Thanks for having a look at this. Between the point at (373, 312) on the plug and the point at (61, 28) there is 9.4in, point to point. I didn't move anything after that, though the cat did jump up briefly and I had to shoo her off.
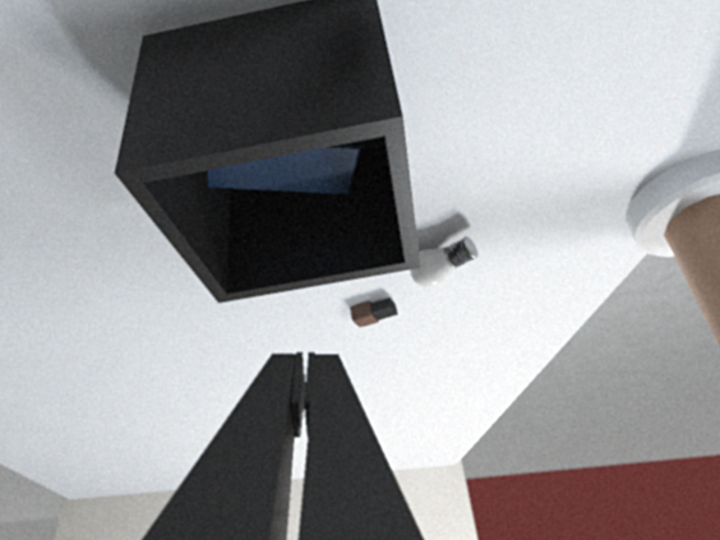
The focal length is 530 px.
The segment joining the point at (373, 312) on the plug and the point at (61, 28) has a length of 9.4in.
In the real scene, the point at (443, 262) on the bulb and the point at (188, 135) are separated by 7.2in, point to point.
